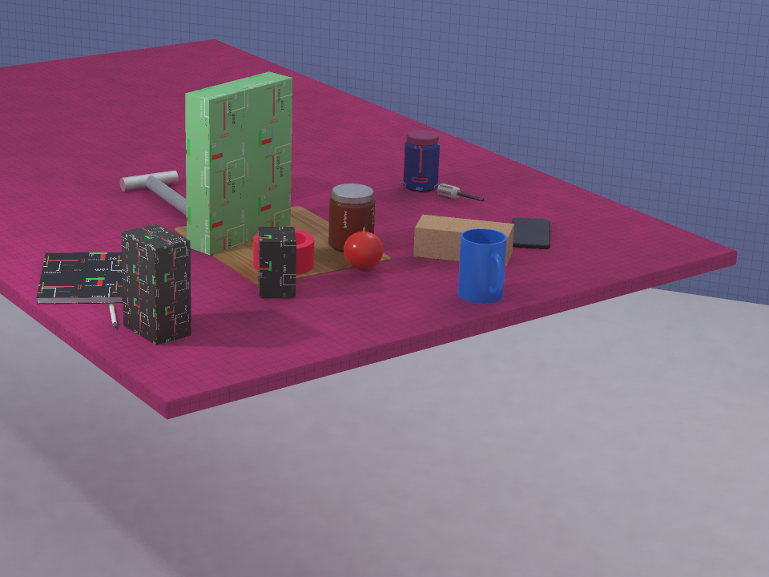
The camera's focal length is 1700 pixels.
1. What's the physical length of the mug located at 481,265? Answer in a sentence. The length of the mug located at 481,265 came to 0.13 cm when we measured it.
About 0.13m, going by the photo. Is 0.13 cm a typo?
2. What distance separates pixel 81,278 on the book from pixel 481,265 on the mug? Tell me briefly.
Around 0.66m.
